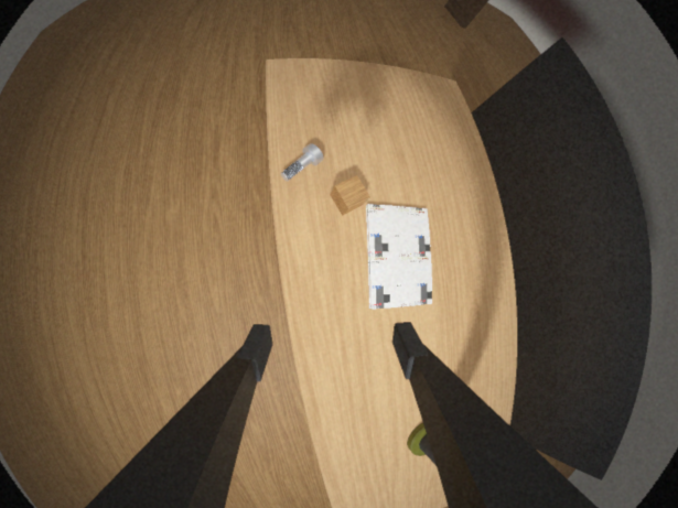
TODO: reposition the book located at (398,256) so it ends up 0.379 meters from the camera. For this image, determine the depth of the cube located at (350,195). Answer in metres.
0.374
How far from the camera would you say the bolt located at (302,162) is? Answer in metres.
0.379
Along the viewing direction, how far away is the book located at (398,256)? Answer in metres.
0.417
